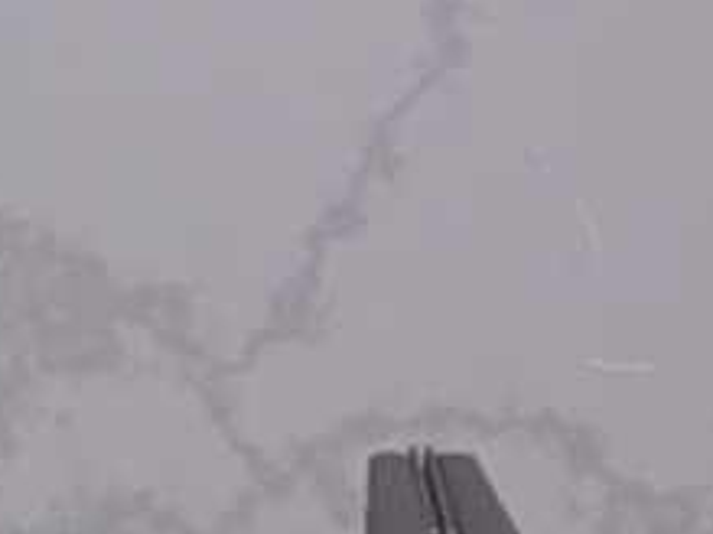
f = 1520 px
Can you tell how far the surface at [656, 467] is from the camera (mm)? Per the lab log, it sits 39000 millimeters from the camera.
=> 39000 millimeters can't be right. It looks like about 245 millimeters.
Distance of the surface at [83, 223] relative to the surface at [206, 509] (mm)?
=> 48 millimeters
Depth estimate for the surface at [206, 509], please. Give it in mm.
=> 232 millimeters
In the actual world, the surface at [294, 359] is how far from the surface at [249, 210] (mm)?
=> 24 millimeters
